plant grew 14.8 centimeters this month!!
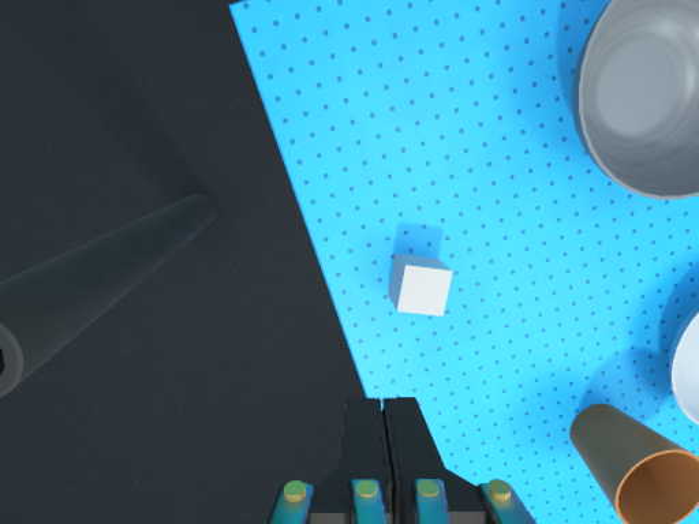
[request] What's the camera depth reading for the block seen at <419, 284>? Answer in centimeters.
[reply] 37.4
